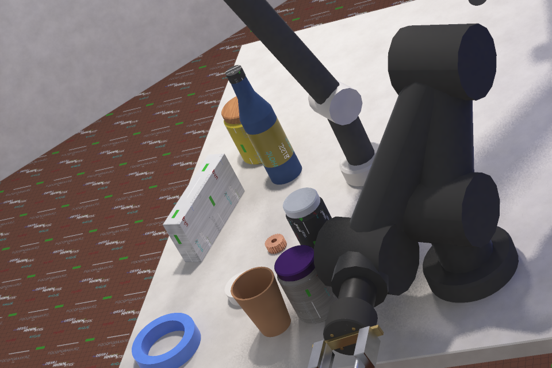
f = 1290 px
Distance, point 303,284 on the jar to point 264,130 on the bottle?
0.4 m

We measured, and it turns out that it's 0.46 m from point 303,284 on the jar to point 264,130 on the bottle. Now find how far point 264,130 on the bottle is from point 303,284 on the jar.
0.46 m

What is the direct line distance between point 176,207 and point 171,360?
0.35 m

